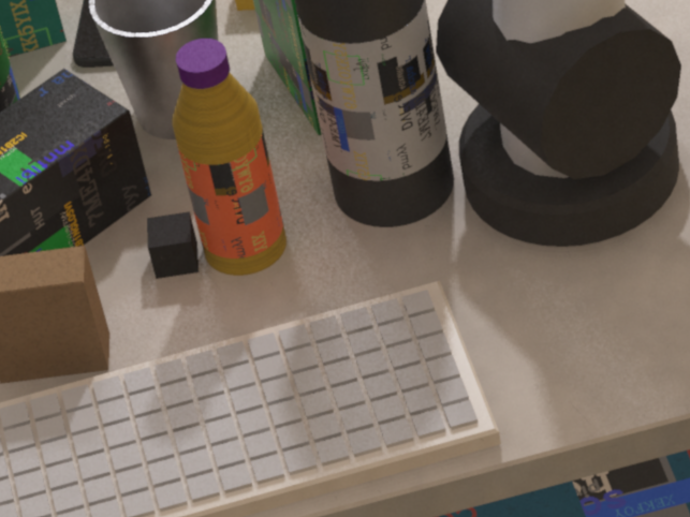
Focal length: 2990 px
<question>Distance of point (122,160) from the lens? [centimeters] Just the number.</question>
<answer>186</answer>
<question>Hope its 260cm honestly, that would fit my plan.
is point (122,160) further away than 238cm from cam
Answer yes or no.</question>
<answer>no</answer>
